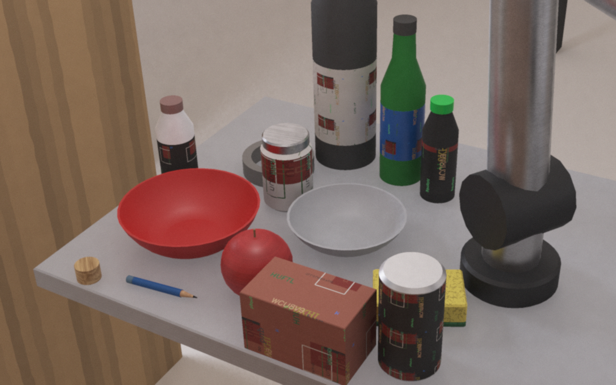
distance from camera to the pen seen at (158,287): 106.3 cm
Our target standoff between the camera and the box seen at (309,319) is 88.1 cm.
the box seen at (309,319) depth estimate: 90.5 cm
